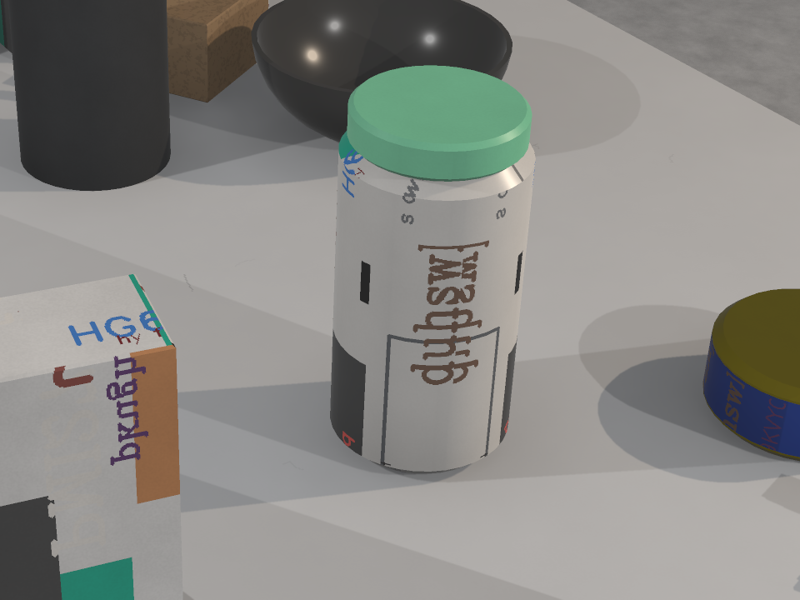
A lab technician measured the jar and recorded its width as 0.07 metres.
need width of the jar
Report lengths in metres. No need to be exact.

0.07 metres

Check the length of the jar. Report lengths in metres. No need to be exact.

0.16 metres

